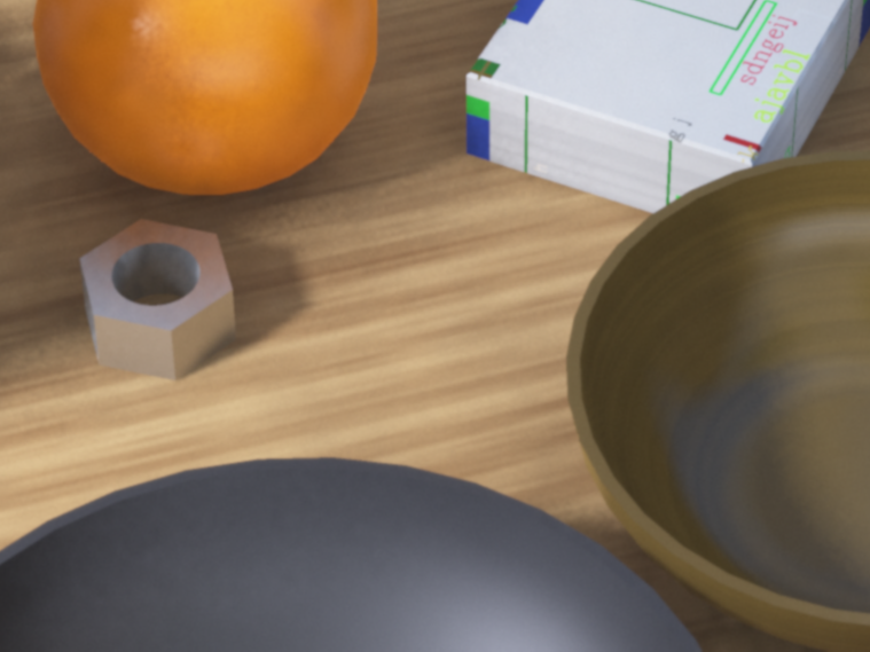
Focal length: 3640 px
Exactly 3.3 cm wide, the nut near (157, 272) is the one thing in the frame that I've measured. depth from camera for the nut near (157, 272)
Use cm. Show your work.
True span = 3.3 cm, as given
Edges: (87, 317), (229, 281)
Span in pixels = √((229 - 87)² + (317 - 281)²) = 146 px
Depth = focal length · true span / span in pixels = 3640 · 3.3 / 146 = 82.3 cm
